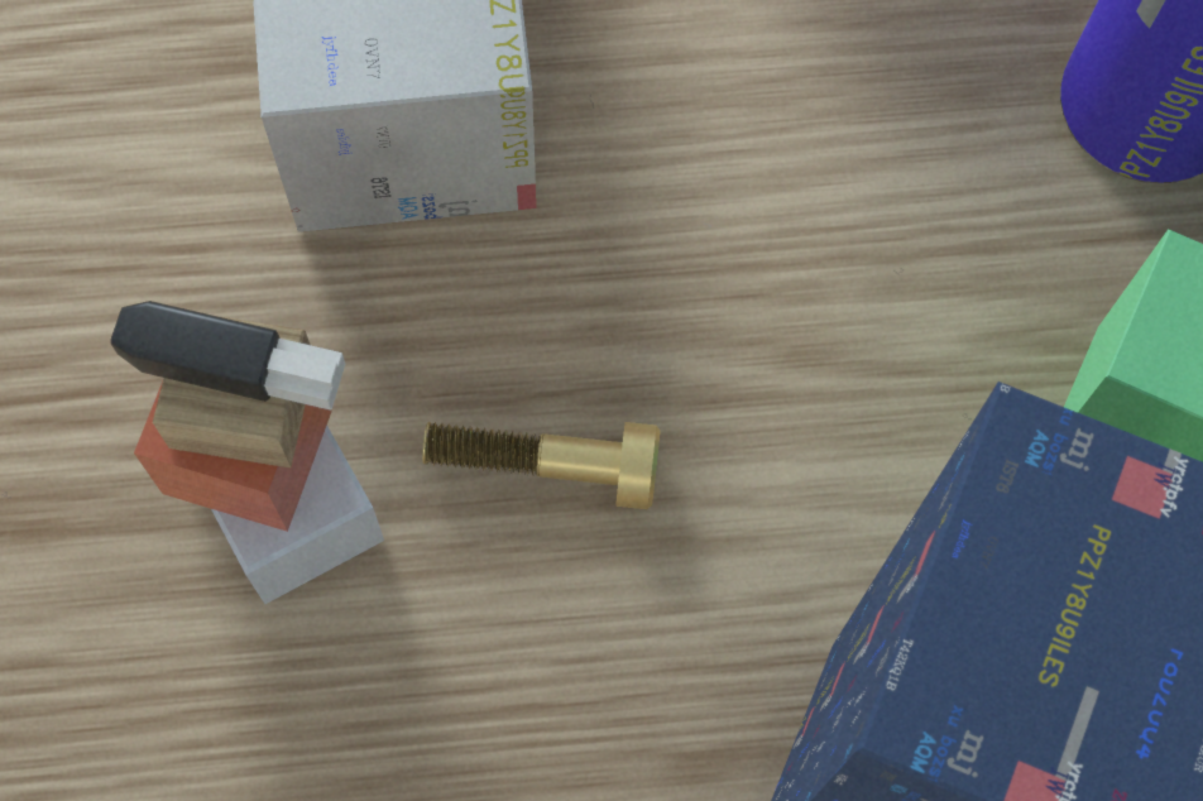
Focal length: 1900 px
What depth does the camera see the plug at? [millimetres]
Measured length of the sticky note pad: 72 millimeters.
420 millimeters from the camera.

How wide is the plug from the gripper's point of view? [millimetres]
15 millimeters

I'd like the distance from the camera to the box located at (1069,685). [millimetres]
I'd estimate 294 millimeters.

